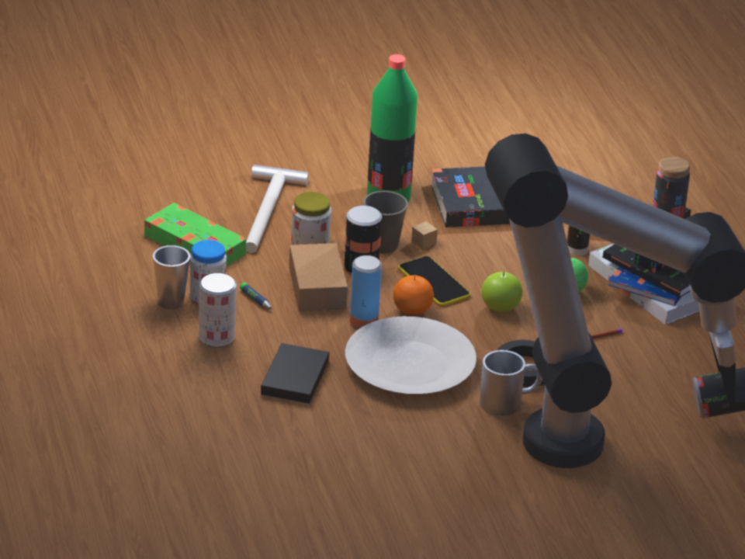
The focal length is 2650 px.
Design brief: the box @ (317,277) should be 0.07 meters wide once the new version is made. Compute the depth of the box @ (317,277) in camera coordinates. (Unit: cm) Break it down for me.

Physical size ~ 9.8 cm
Endpoints: (291, 278), (344, 275)
Size in pixels = sqrt((344 - 291)**2 + (278 - 275)**2) = 53 px
Distance = focal length * physical size / size in pixels = 2650 * 9.8 / 53 = 490.0 cm
